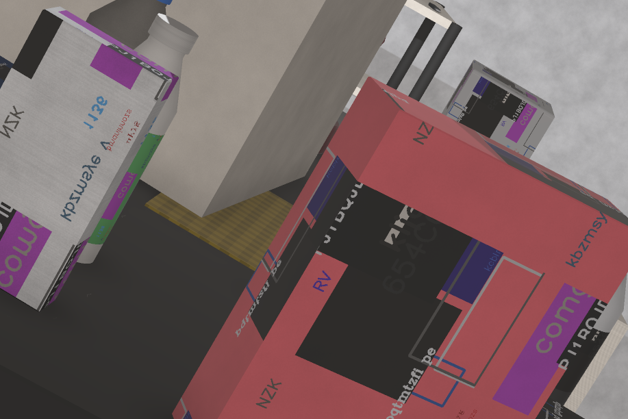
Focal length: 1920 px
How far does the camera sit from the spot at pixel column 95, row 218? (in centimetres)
112.5
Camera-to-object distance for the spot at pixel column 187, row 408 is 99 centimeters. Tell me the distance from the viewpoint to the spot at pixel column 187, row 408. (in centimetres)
99
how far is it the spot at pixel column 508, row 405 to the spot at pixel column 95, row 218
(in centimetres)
24.5
